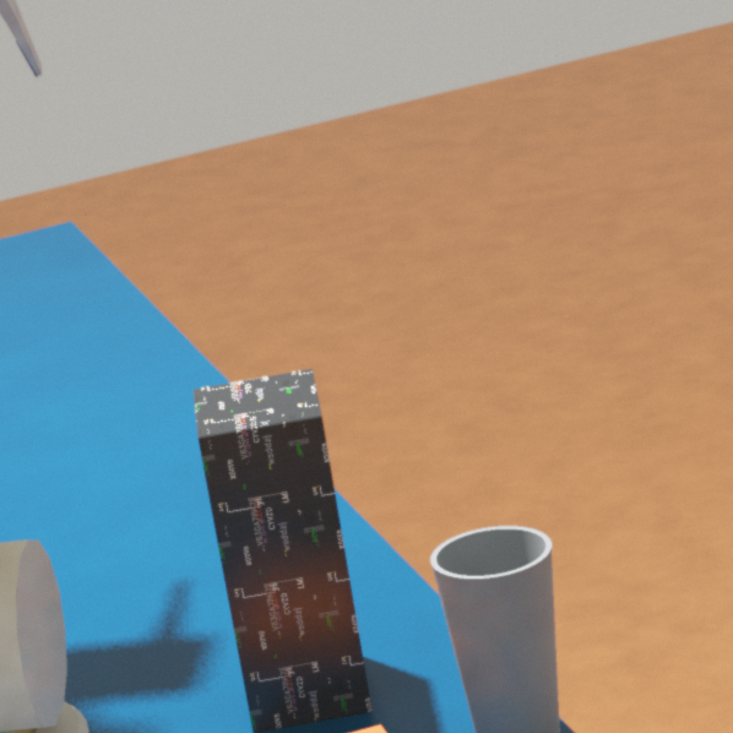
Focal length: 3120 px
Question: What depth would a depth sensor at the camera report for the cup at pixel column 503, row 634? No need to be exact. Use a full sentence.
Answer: The distance from the camera to the cup at pixel column 503, row 634 is 5 ft.

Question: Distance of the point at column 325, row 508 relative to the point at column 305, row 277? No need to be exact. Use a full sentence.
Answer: The segment joining the point at column 305, row 277 and the point at column 325, row 508 has a length of 12 ft.

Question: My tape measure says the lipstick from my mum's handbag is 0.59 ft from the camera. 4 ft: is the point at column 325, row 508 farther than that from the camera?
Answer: Yes.

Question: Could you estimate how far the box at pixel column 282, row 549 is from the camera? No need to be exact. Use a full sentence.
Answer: Relative to the camera, the box at pixel column 282, row 549 sits at a depth of 6 ft.

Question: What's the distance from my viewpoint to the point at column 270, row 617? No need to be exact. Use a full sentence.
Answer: In camera coordinates, the point at column 270, row 617 has a depth of 6 ft.

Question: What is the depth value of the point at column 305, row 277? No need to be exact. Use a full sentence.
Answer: In camera coordinates, the point at column 305, row 277 has a depth of 18 ft.

